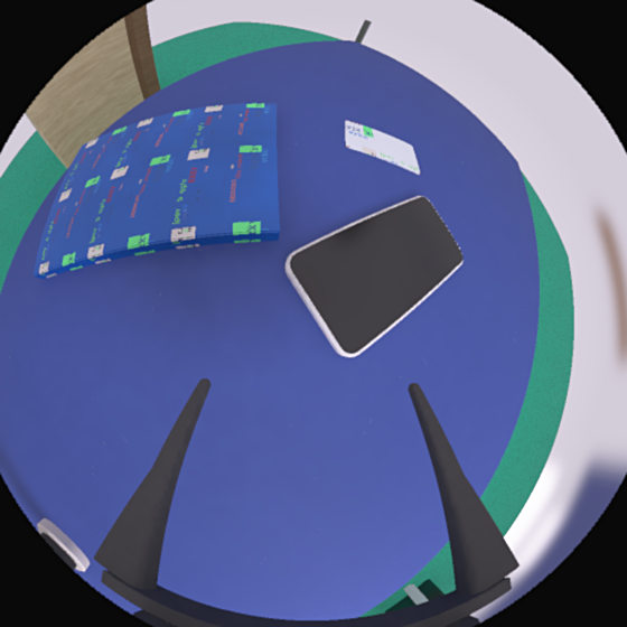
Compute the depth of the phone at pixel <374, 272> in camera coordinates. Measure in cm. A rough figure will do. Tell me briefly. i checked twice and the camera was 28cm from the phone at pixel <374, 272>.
That's given as 28cm.

